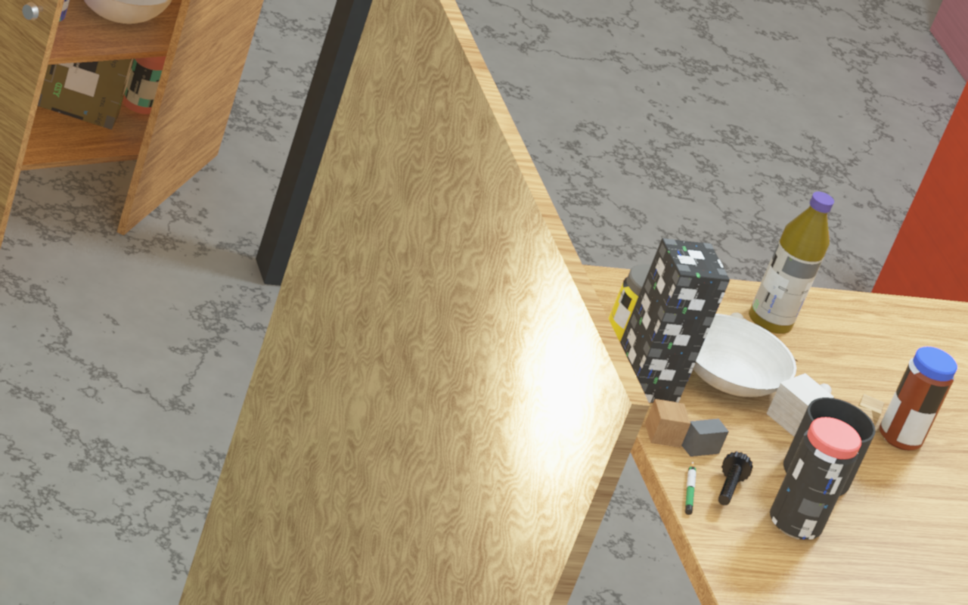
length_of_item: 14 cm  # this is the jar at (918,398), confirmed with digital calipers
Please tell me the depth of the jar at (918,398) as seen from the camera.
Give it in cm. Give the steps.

Physical span = 14.0 cm, as given
Edge pixels: (895, 446), (941, 350)
Span in pixels = √((941 - 895)² + (446 - 350)²) = 106 px
Focal length ≈ 2960 px
Depth = focal length · physical span / span in pixels = 2960 · 14.0 / 106 = 390.9 cm
